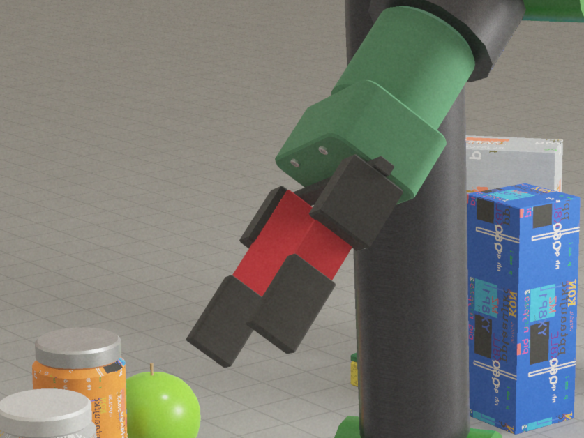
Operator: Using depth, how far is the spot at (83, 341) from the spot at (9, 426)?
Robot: approximately 0.15 metres
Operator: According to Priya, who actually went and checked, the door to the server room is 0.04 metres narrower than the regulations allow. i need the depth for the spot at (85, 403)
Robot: approximately 1.38 metres
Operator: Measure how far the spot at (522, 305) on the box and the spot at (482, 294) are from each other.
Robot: approximately 0.04 metres
